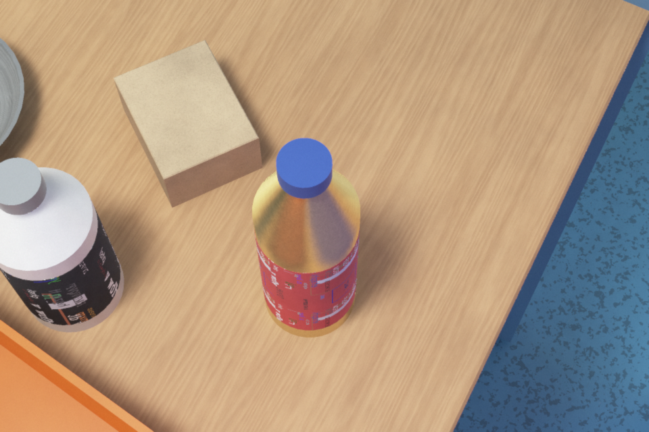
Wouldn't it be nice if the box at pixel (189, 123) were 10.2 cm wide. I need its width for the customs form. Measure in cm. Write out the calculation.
Distance ≈ 76.9 cm
Endpoints: (141, 145), (236, 98)
Span in pixels = √((236 − 141)² + (145 − 98)²) = 106 px
Focal length ≈ 1100 px
Real span = distance × span in pixels / focal length = 76.9 × 106 / 1100 = 7.4 cm
